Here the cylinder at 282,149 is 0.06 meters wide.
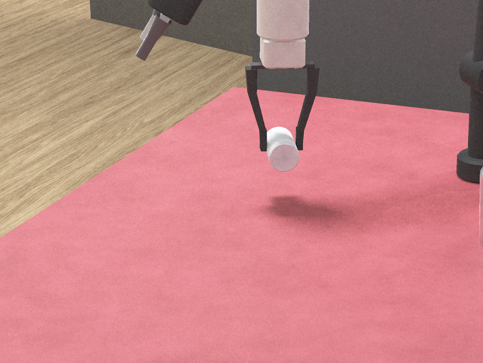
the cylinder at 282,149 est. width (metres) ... 0.06
